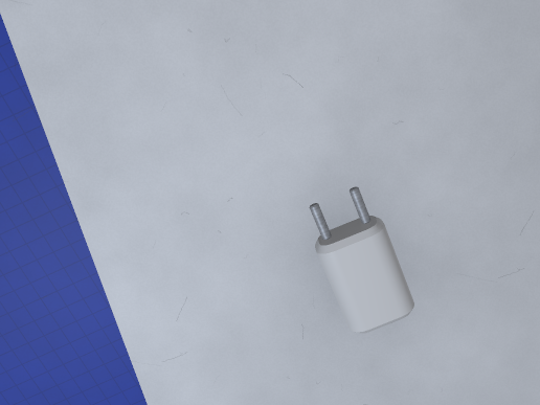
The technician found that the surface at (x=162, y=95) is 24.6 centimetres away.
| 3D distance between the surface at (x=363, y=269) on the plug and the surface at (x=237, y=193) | 7 centimetres |
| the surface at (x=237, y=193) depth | 25.7 centimetres |
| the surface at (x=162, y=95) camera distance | 24.6 centimetres |
